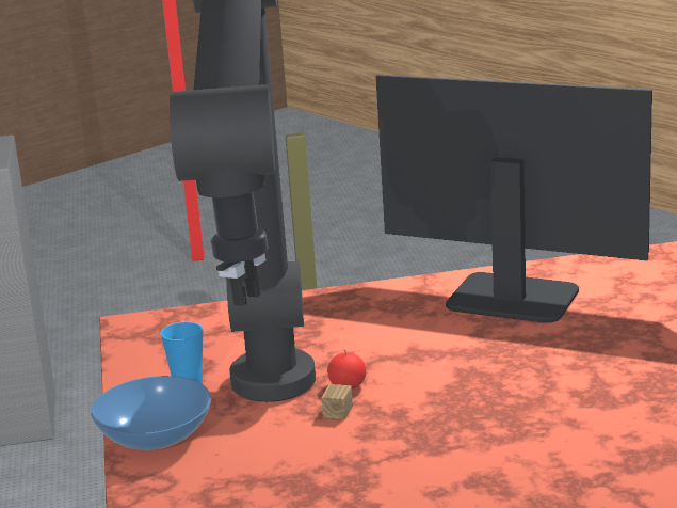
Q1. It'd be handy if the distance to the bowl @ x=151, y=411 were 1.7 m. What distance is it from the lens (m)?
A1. 2.26 m

